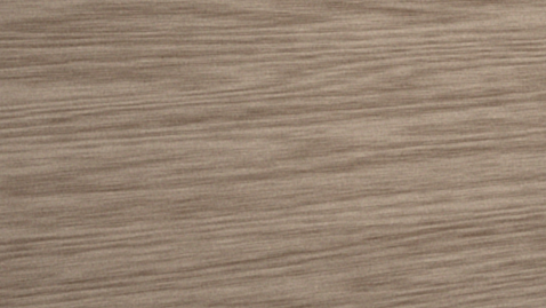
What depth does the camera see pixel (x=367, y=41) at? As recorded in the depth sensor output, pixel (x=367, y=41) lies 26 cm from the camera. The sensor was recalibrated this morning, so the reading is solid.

26 cm

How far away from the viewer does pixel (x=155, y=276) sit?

about 22 cm

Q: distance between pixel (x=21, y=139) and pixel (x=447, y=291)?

about 17 cm

